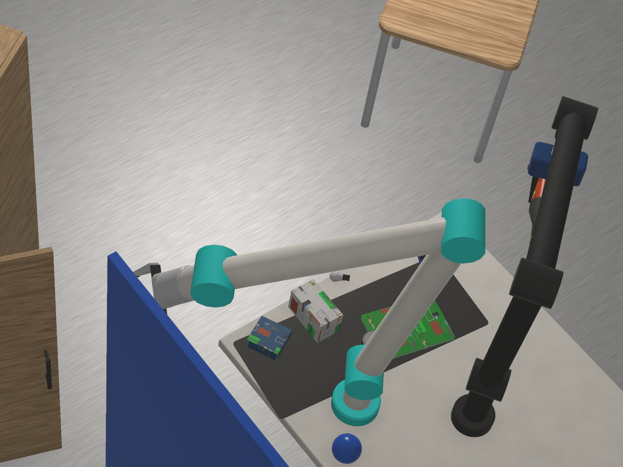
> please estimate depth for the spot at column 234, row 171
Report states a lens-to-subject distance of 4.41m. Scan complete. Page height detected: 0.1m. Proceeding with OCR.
You said it's 4.41m.
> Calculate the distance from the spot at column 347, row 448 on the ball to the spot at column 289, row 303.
0.42m
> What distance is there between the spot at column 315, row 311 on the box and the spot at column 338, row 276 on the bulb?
Straight line: 0.16m.
